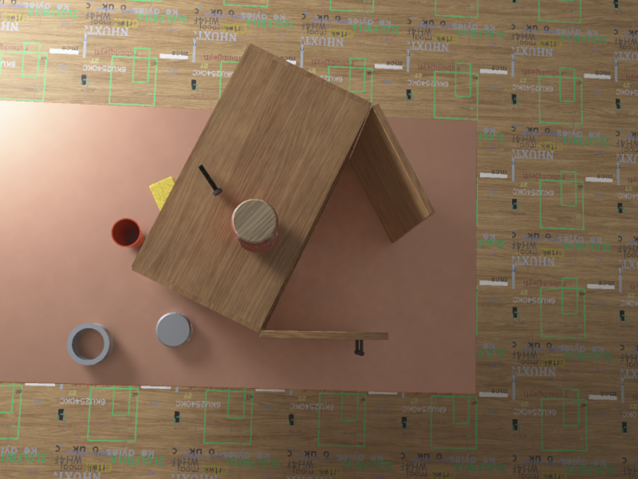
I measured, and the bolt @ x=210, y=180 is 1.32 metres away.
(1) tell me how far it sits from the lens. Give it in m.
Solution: 1.32 metres
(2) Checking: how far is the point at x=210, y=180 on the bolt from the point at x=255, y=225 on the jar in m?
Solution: 0.17 metres
